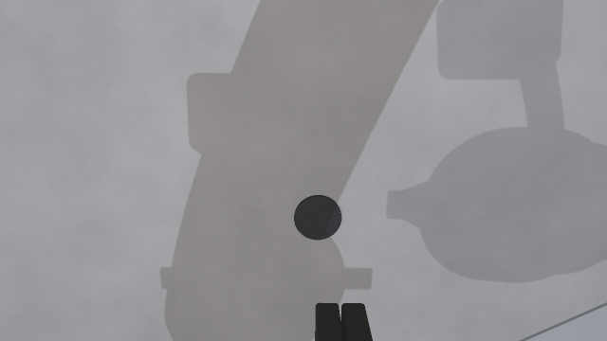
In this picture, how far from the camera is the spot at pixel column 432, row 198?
194mm
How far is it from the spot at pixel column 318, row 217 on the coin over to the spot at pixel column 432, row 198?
60mm
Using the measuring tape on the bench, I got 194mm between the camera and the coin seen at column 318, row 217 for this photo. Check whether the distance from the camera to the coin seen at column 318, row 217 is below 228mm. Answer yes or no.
yes
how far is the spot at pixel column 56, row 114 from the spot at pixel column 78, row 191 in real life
40mm
